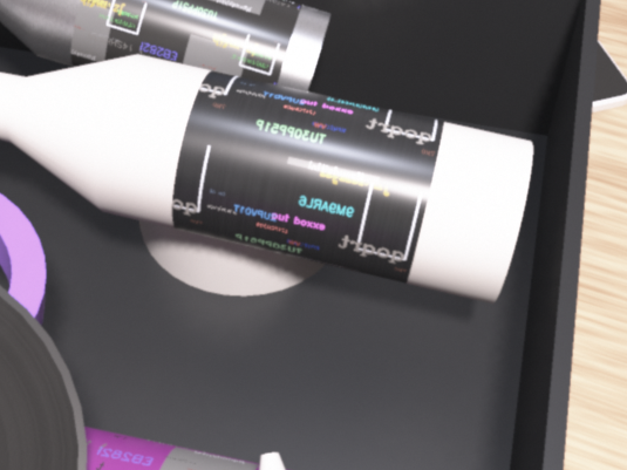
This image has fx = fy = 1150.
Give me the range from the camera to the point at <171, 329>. It's 58.4 centimeters away.
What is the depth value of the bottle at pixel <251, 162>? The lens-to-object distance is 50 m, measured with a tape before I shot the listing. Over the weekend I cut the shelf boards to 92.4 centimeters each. 50 m can't be right. It looks like about 50.1 centimeters.
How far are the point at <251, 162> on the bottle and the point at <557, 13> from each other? My estimate is 20.9 centimeters.
